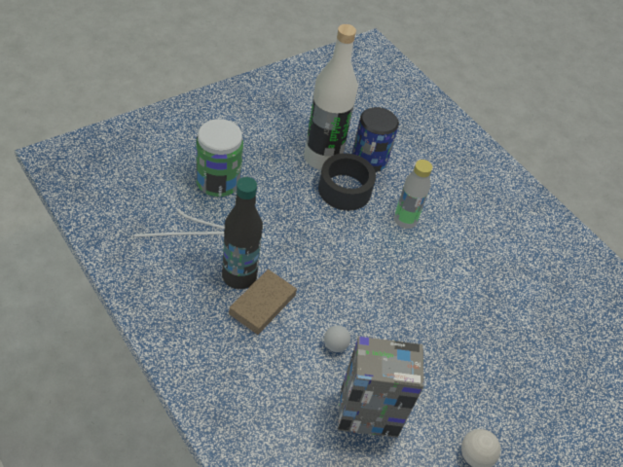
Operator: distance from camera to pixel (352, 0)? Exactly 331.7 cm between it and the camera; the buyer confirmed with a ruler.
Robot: 331.7 cm from the camera.
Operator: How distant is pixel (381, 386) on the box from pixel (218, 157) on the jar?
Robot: Straight line: 50.2 cm.
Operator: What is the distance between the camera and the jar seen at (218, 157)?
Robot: The camera is 128.2 cm from the jar seen at (218, 157).
